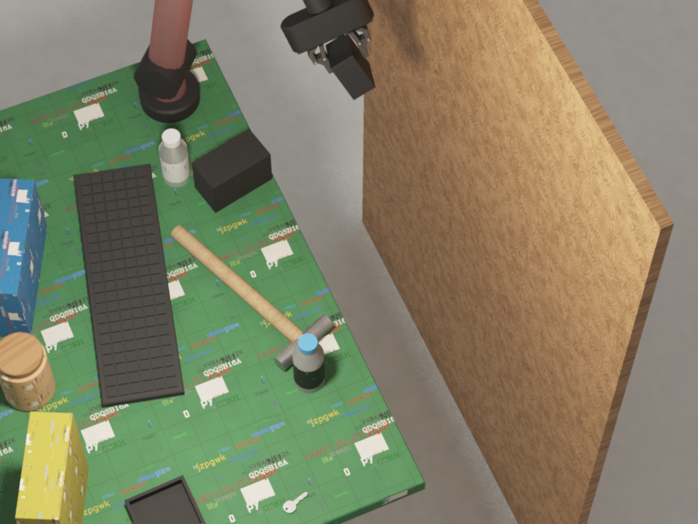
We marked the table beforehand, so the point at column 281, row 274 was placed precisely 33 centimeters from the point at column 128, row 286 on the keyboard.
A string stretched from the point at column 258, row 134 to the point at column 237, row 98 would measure 14 centimeters.
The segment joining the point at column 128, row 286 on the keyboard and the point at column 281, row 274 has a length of 33 centimeters.
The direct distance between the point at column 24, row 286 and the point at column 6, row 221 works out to 14 centimeters.
